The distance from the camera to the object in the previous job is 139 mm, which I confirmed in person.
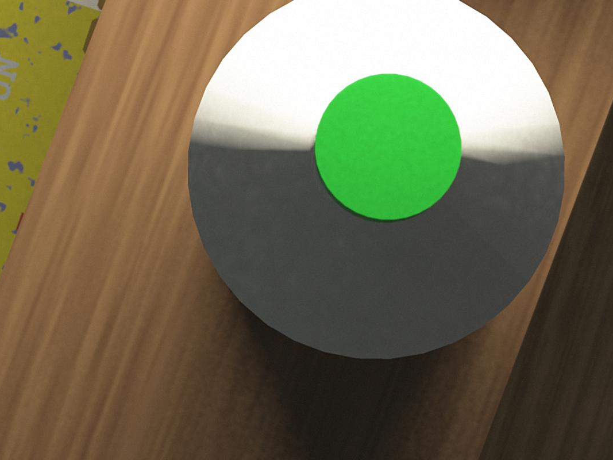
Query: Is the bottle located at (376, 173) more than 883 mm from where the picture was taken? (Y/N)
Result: N
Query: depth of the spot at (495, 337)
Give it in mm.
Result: 863
